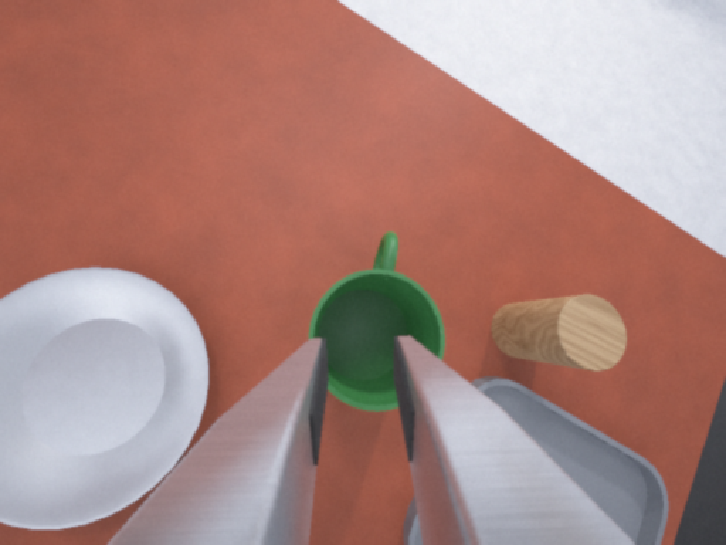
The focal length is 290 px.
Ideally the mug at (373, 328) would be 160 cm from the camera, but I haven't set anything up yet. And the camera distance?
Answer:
~24.8 cm
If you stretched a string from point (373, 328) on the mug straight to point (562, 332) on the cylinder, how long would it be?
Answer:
~13.5 cm
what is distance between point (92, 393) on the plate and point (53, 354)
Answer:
~4.3 cm
